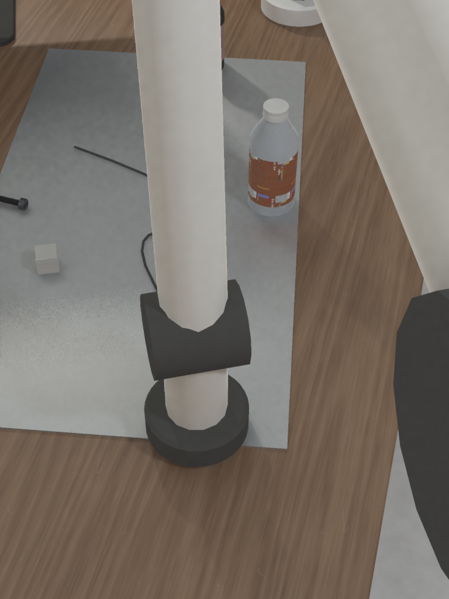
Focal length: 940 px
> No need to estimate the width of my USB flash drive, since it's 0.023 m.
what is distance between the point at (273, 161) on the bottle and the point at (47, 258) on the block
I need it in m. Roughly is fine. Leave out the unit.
0.29
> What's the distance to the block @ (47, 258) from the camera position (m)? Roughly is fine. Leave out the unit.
1.09
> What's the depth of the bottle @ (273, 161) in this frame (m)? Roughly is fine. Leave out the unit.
1.11
